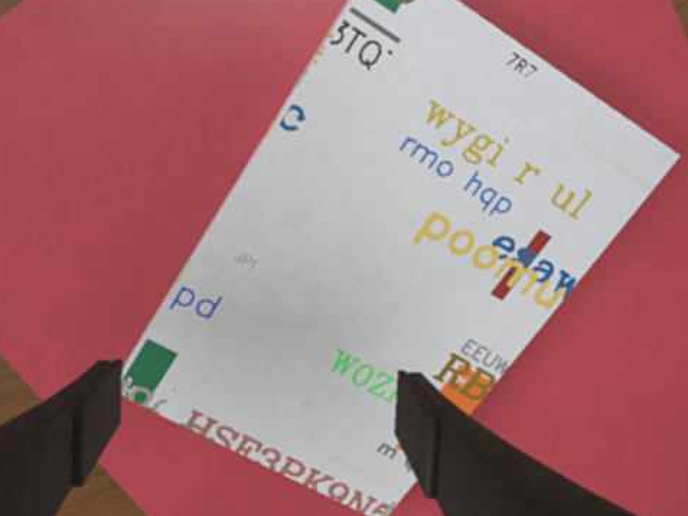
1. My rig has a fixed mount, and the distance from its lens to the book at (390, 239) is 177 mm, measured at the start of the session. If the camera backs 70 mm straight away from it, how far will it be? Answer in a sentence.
That comes to 247 mm.
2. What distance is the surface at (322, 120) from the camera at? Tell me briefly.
162 mm.
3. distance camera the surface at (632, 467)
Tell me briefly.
227 mm.
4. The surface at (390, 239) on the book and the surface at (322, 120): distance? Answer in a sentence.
It comes to 38 mm.
